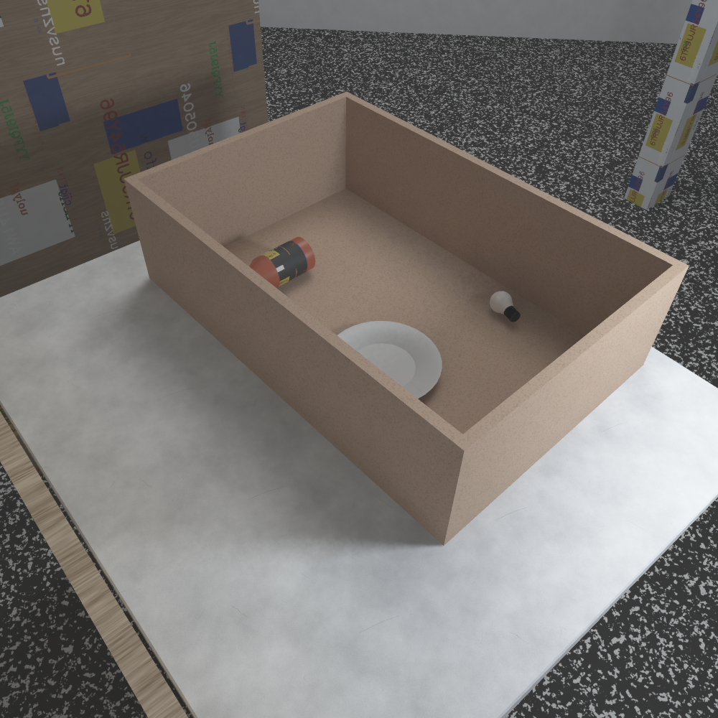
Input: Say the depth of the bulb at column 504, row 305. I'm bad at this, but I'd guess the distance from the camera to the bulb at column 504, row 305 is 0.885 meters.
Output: Somewhere near 0.964 meters.
